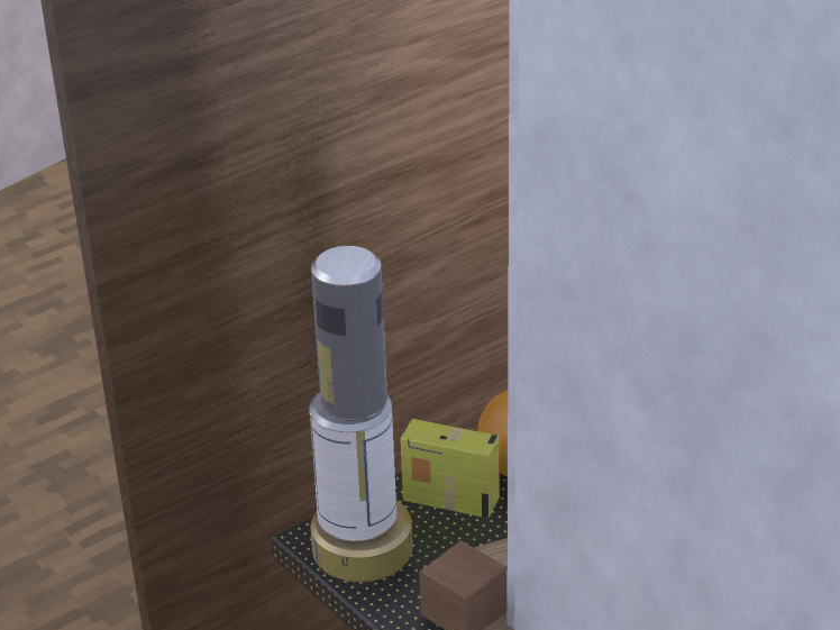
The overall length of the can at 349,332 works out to 14 cm.
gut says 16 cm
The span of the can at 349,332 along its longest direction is 14 cm.
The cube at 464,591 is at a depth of 142 cm.
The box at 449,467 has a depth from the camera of 155 cm.
